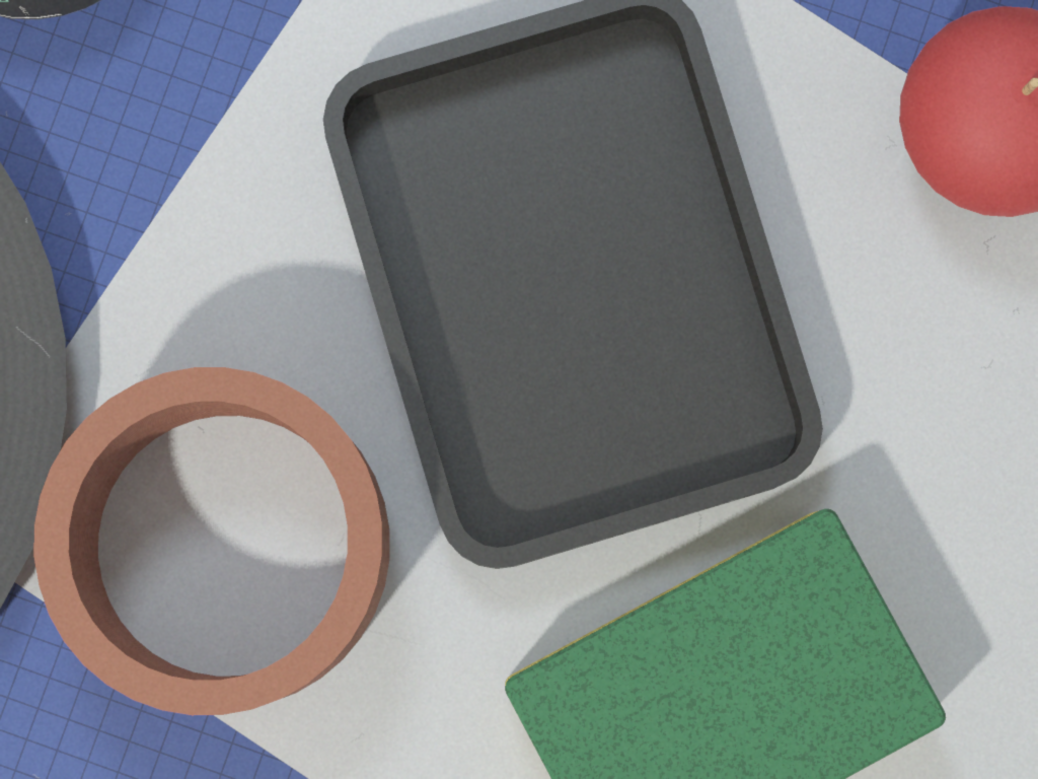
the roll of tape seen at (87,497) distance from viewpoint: 26 inches
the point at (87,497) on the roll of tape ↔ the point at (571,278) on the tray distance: 6.1 inches
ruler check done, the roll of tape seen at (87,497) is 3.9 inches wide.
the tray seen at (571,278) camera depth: 28.3 inches
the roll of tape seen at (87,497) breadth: 3.9 inches
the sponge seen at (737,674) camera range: 26.8 inches
